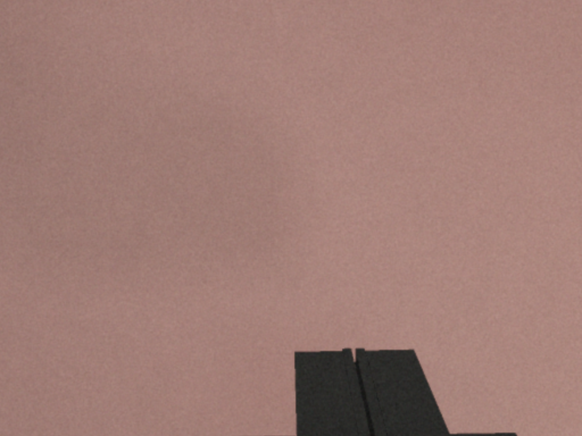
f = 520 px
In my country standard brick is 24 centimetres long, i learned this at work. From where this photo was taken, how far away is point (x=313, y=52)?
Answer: Approximately 22.3 centimetres.
